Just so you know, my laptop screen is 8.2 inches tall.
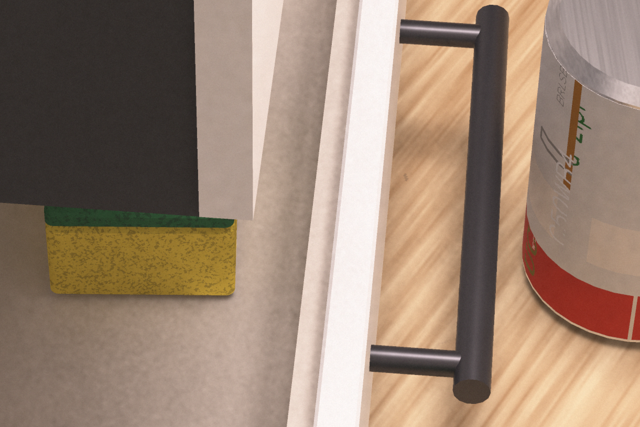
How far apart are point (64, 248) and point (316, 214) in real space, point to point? 3.7 inches
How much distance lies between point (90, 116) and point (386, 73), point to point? 9.3 inches
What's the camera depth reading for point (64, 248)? 32.8 inches
